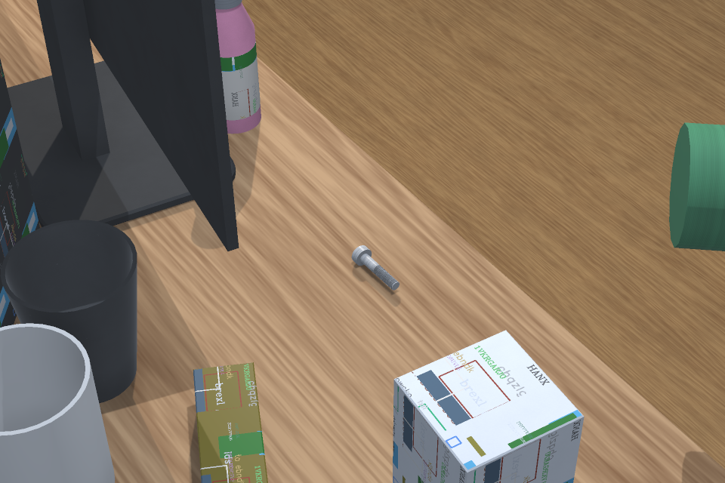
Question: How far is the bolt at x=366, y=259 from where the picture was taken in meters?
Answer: 1.017 m, roughly.

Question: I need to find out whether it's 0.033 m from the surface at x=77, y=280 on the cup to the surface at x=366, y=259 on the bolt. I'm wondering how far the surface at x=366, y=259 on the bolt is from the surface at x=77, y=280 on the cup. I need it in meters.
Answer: Around 0.224 m, point to point.

